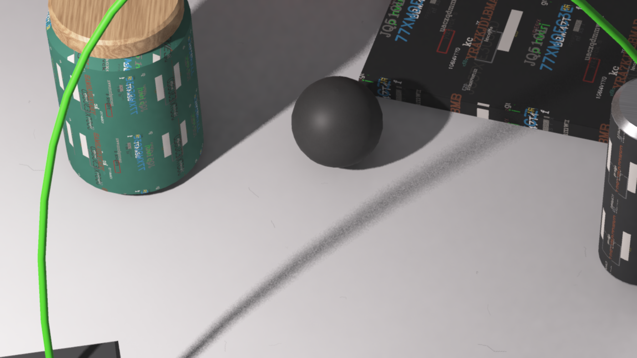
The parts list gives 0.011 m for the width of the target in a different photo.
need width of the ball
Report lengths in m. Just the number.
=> 0.06
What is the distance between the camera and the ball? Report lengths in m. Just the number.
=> 1.41
